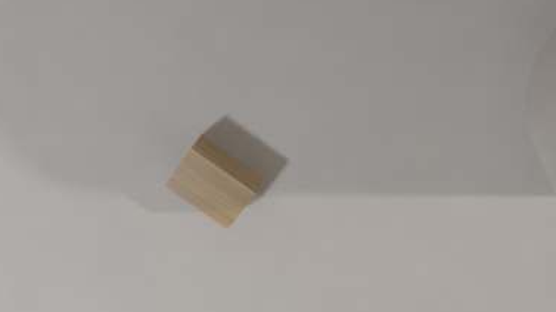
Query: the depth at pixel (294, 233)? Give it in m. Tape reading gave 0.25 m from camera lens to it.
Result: 0.25 metres
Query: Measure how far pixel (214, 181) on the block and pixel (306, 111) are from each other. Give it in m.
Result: 0.036 metres
